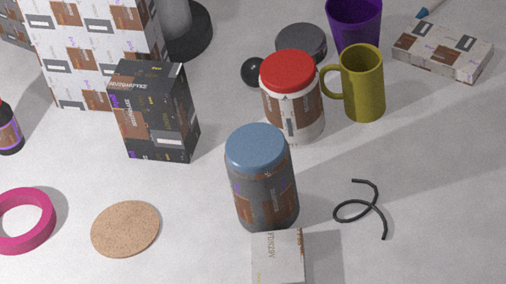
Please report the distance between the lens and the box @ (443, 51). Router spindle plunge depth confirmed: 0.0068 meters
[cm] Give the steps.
Actual size ≈ 15.0 cm
Edge pixels: (400, 36), (485, 66)
Size in pixels = sqrt((485 - 400)^2 + (66 - 36)^2) = 90 px
Focal length ≈ 1040 px
Depth = focal length * actual size / size in pixels = 1040 * 15.0 / 90 = 173.3 cm
